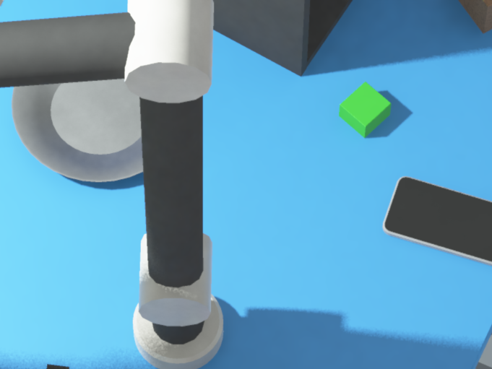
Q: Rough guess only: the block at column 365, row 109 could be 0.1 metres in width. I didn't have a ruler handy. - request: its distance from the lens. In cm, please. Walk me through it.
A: Real size: about 5.0 cm
Edges: (349, 124), (380, 93)
Size in pixels = sqrt((380 - 349)^2 + (124 - 93)^2) = 44 px
Focal length: about 2590 px
Distance = focal length * real size / size in pixels = 2590 * 5.0 / 44 = 294.3 cm
